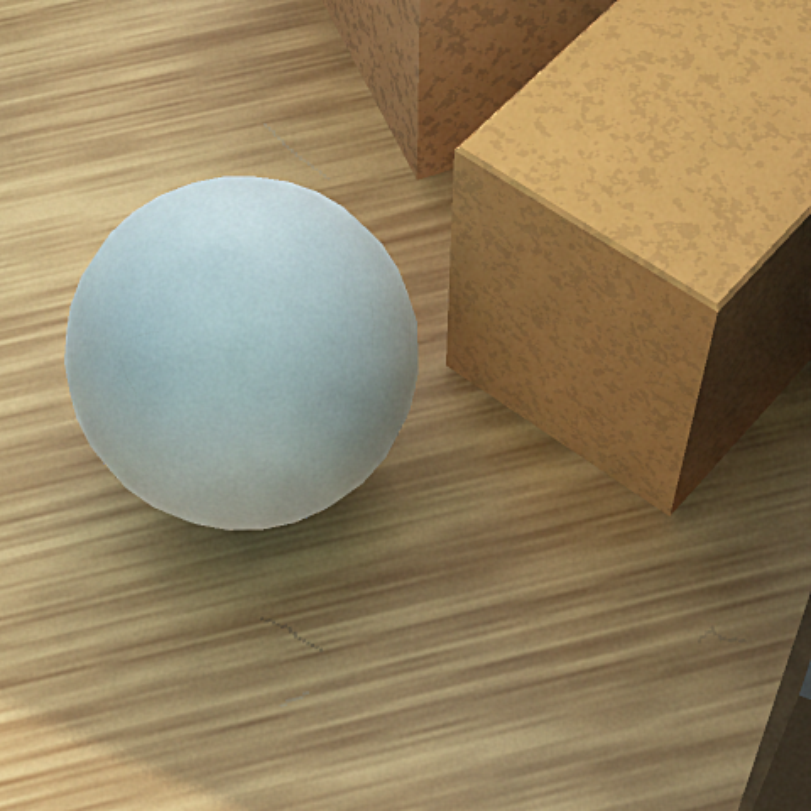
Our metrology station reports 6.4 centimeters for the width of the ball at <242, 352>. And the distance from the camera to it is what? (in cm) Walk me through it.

Physical size = 6.4 cm (your figure)
Edge pixels: (65, 353), (416, 353)
Size in the image = 416 - 65 = 351 px
Focal length ≈ 1900 px
Distance from the camera = focal length · physical size / size in the image = 1900 · 6.4 / 351 = 34.6 cm
